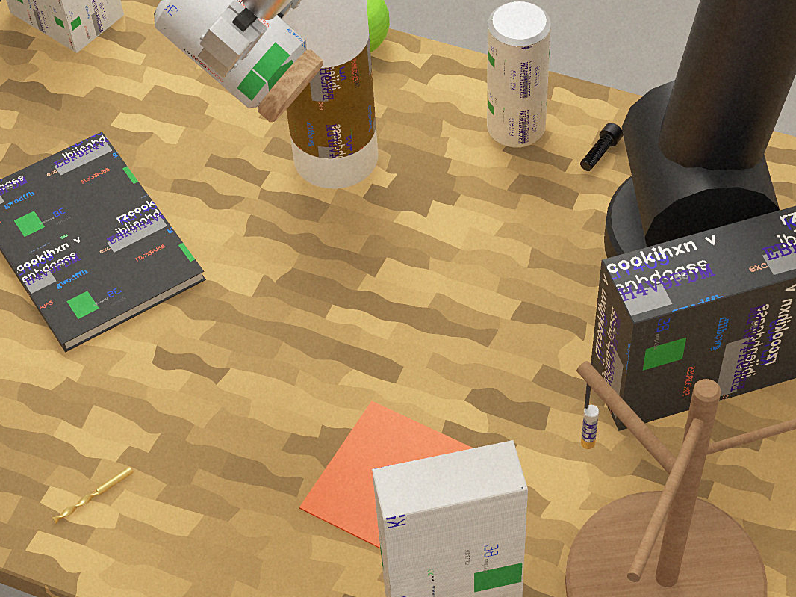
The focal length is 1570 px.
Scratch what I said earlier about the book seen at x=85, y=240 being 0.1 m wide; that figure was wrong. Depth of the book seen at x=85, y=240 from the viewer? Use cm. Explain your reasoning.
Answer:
Physical size: about 13.2 cm
Edges: (19, 280), (149, 197)
Size in pixels = sqrt((149 - 19)^2 + (280 - 197)^2) = 154 px
Depth = focal length * physical size / size in pixels = 1570 * 13.2 / 154 = 134.6 cm
